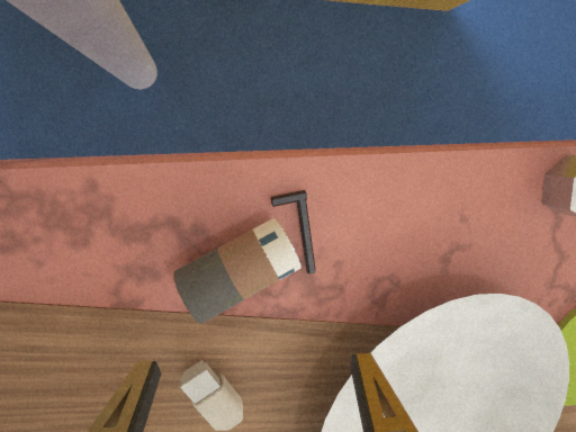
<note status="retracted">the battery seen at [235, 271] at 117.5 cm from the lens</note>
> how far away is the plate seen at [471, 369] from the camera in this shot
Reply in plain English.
It's 21.8 cm away.
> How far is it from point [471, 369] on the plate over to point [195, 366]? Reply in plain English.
17.7 cm
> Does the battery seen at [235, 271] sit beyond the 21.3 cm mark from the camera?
nope
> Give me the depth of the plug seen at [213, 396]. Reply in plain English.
About 16 cm from the camera.
